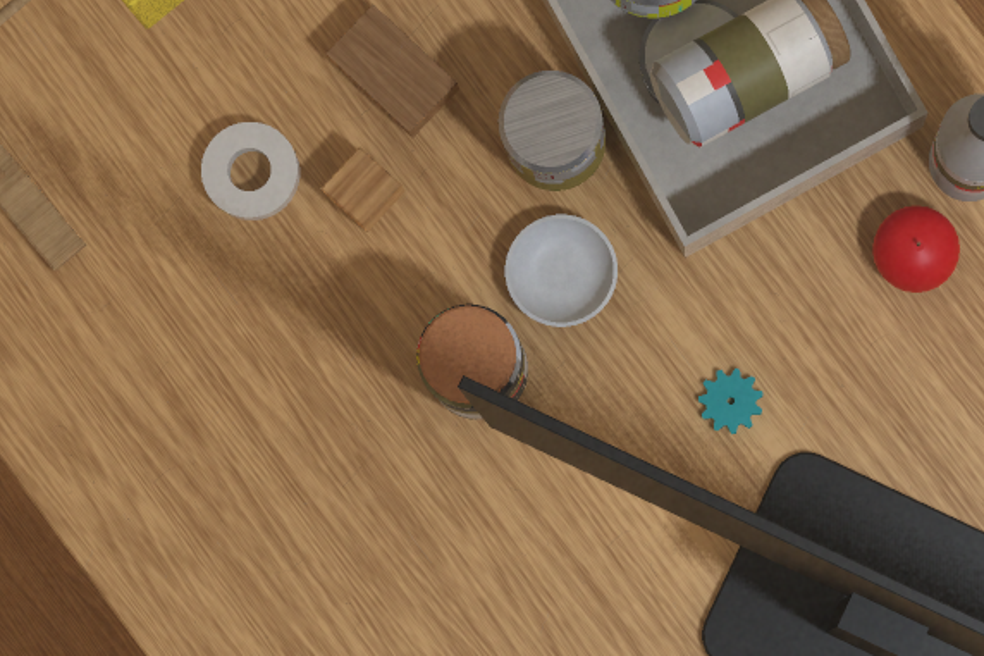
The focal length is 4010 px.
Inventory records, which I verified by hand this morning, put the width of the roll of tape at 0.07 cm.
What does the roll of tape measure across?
Roughly 0.07 meters. The 0.07 cm figure must have the wrong number or unit.
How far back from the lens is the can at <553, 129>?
2.84 meters
